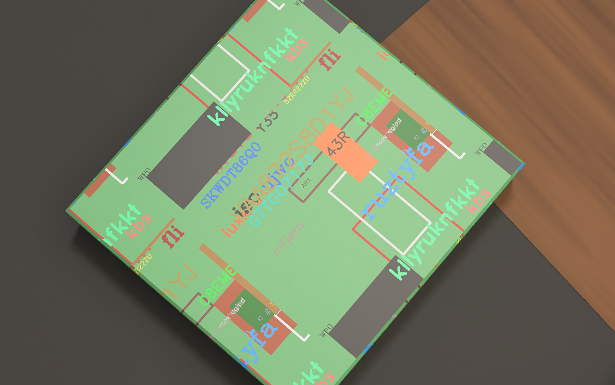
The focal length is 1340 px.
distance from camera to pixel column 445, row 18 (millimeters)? 399 millimetres
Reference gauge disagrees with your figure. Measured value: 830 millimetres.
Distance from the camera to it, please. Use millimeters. 830 millimetres
